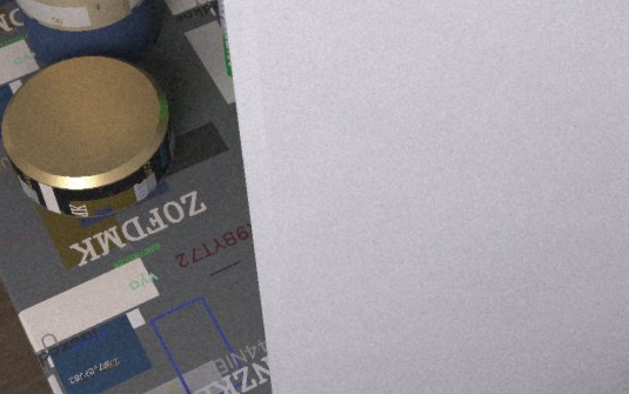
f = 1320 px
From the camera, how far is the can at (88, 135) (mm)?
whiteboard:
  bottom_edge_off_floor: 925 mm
About 675 mm.
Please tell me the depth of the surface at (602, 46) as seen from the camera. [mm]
About 342 mm.
